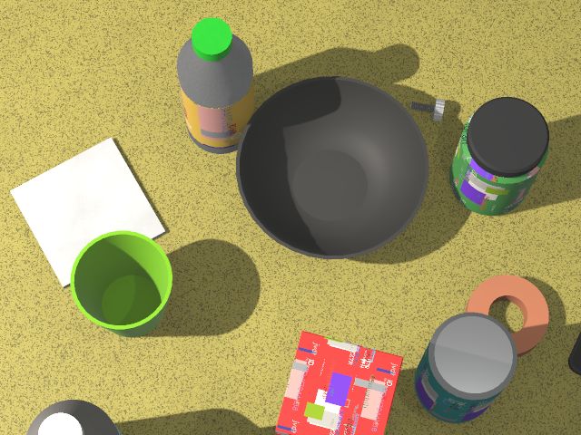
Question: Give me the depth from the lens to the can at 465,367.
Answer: Approx. 107.1 centimetres.

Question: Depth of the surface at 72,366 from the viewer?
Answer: Approx. 119.2 centimetres.

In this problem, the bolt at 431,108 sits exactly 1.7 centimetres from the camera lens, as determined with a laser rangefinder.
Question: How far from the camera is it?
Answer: About 124.7 centimetres, going by the photo. Is 1.7 centimetres a typo?

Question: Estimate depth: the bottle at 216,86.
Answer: Approx. 111.4 centimetres.

